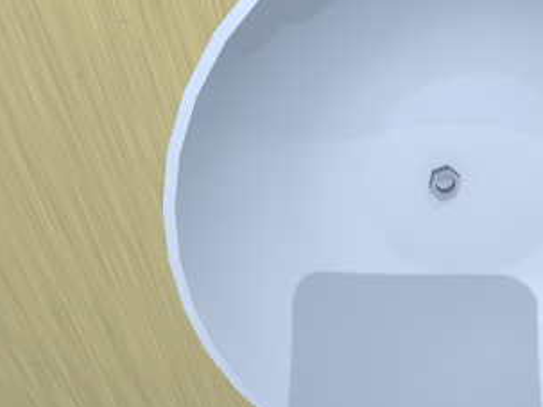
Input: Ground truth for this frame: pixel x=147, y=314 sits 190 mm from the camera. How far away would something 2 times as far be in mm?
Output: 380 mm
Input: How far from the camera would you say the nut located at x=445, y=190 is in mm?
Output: 155 mm
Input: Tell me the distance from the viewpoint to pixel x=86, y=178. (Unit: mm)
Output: 175 mm
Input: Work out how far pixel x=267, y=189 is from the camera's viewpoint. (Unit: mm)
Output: 149 mm
